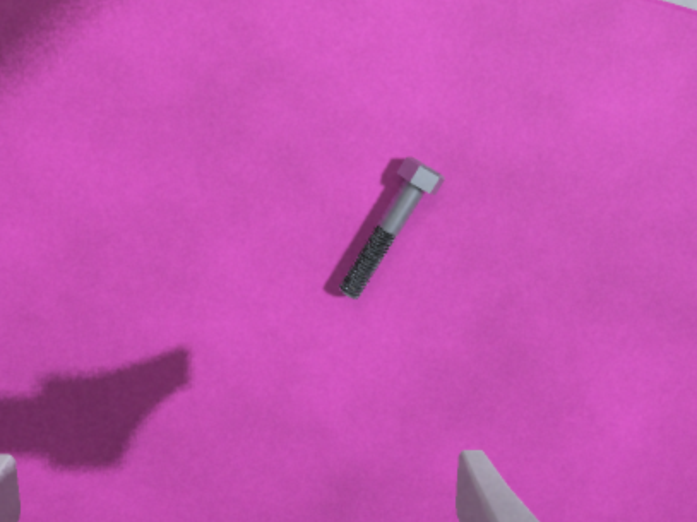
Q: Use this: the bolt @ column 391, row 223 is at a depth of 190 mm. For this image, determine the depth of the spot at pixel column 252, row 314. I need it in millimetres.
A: Approx. 204 mm.
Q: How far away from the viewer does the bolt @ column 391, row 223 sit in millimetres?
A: 190 mm.
